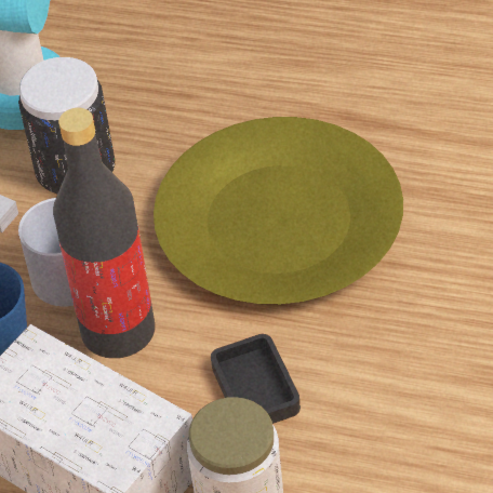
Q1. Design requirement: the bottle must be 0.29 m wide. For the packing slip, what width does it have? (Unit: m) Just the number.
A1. 0.07

